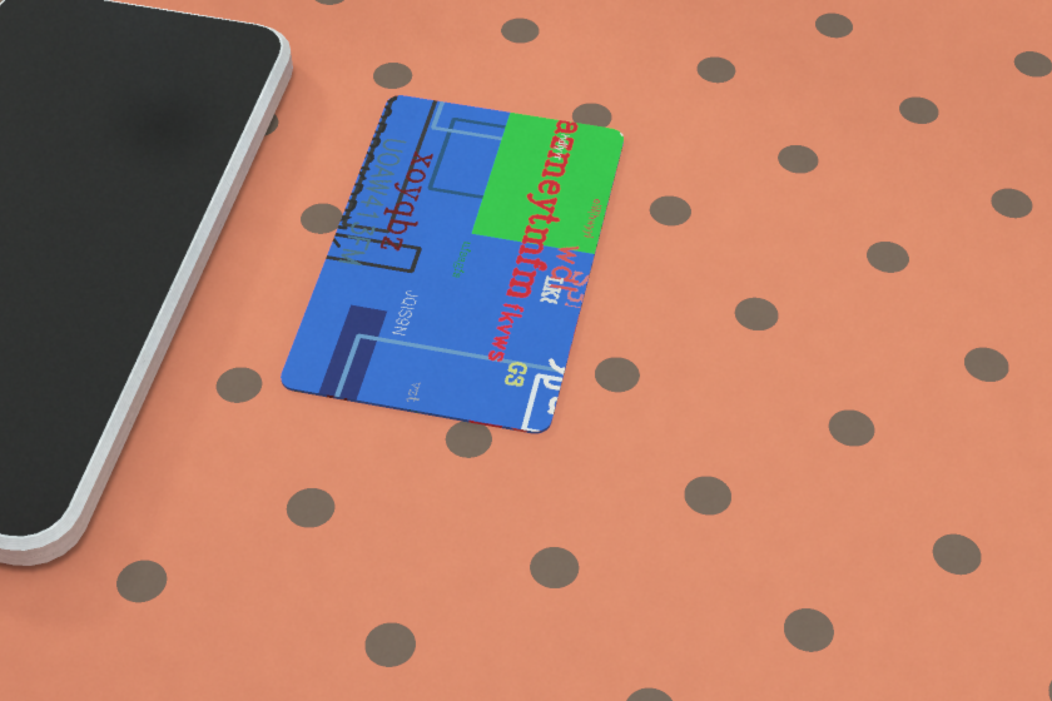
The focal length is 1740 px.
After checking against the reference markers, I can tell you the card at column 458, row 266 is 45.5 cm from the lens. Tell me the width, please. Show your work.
Distance ≈ 45.5 cm (as stated)
Endpoints: (337, 230), (584, 293)
Size in the image = √((584 − 337)² + (293 − 230)²) = 255 px
Physical size = distance × size in the image ÷ focal length = 45.5 × 255 ÷ 1740 = 6.7 cm
